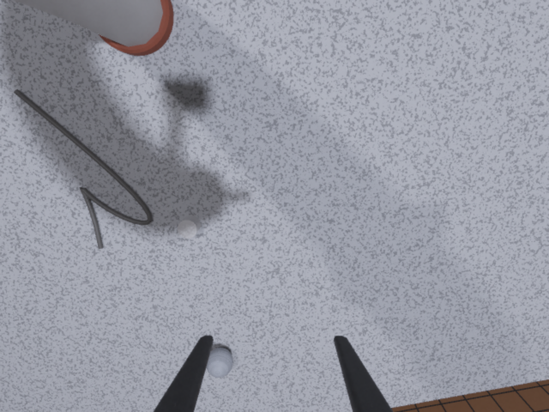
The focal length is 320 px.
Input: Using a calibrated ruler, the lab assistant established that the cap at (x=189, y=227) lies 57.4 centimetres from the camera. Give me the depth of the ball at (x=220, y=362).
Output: 62.8 centimetres from the camera.
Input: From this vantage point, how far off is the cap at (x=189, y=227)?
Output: The depth is 57.4 centimetres.
